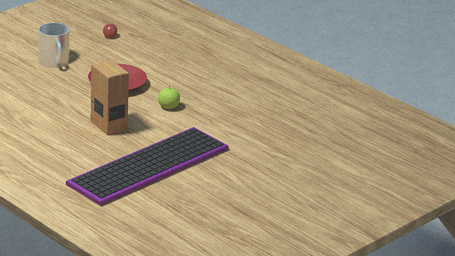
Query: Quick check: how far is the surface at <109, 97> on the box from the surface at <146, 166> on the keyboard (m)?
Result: About 0.23 m.
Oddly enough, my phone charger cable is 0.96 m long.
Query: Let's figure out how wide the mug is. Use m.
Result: About 0.09 m.
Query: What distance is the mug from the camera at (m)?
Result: About 4.51 m.
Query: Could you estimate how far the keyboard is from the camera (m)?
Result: About 4.03 m.
